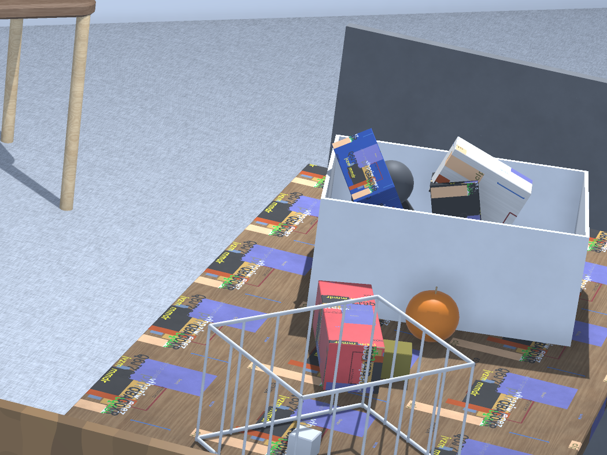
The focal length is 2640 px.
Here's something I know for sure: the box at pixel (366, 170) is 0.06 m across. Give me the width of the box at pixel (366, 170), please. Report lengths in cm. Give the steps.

True size ≈ 6.0 cm (your figure)
Answer: 6.0 cm
